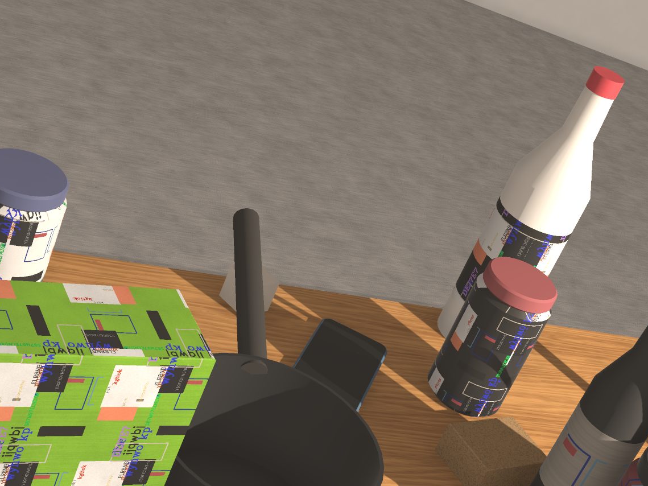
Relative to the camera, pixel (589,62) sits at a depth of 437.8 cm.
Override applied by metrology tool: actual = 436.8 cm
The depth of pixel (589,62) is 436.8 cm.
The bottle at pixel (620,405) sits 102.8 cm from the camera.
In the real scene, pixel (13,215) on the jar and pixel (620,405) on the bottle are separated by 49.3 cm, point to point.
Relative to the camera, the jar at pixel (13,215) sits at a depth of 103.5 cm.
